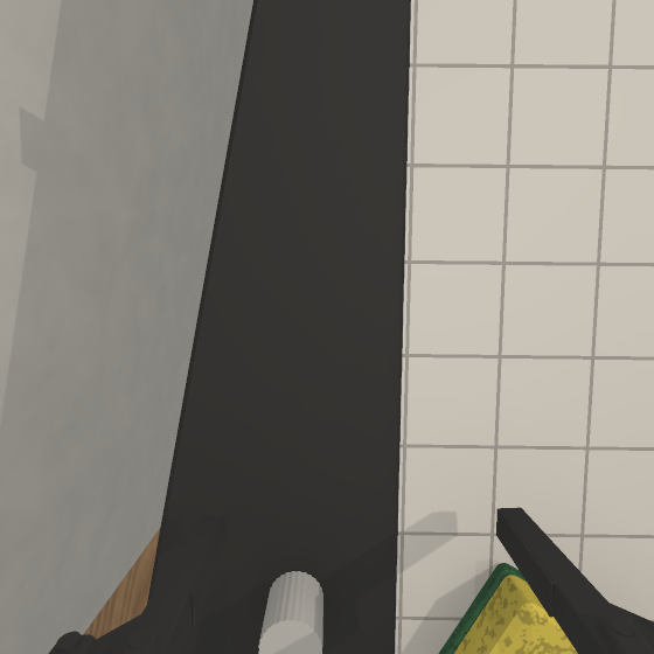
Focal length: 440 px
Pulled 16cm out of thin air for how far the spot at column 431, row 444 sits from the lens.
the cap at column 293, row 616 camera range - 14.3cm
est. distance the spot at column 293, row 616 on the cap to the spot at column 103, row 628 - 129.3cm
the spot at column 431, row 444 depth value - 16.1cm
